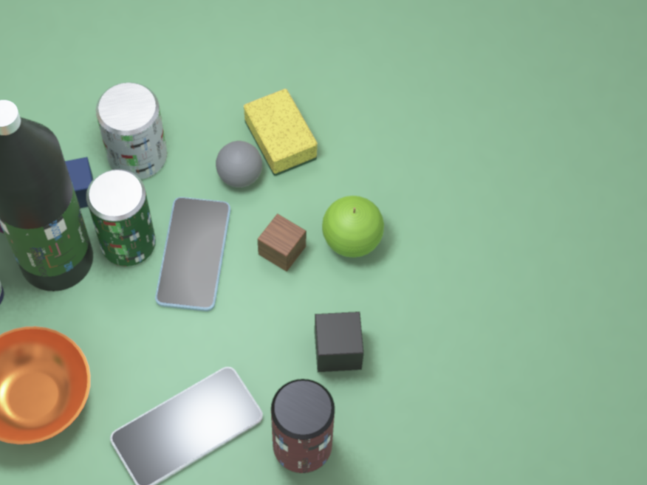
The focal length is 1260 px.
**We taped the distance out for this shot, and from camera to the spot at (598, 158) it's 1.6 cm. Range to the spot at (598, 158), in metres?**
1.6 cm can't be right. It looks like about 1.6 m.

